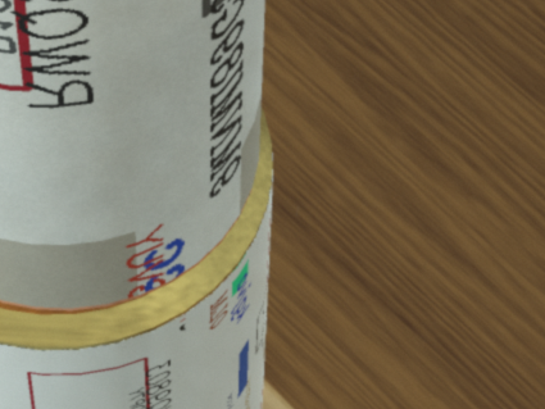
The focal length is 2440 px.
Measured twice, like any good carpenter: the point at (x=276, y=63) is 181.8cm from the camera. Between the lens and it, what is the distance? 181.8cm
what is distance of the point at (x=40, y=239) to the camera about 38.2cm
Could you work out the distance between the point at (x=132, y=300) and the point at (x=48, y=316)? about 1.4cm
